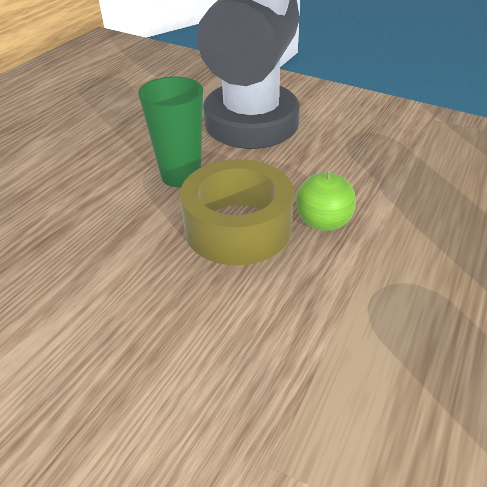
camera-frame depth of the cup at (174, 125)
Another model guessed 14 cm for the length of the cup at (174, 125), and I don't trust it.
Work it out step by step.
Real size ≈ 11.8 cm
Opposite edges: (170, 77), (170, 186)
Size in the image = 186 - 77 = 109 px
Focal length ≈ 540 px
Distance = focal length * real size / size in the image = 540 * 11.8 / 109 = 58.5 cm
